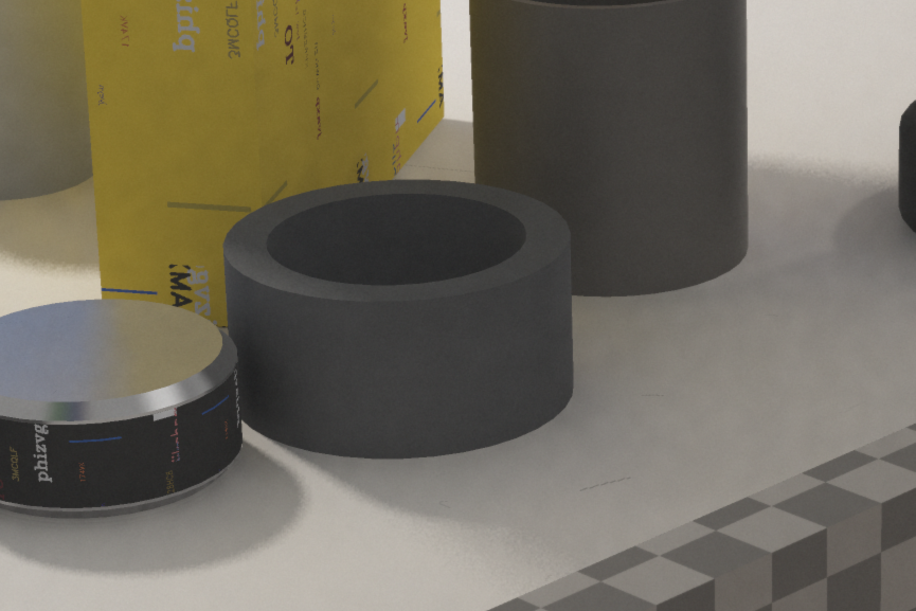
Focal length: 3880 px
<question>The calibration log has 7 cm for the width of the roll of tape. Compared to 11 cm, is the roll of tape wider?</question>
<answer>No.</answer>
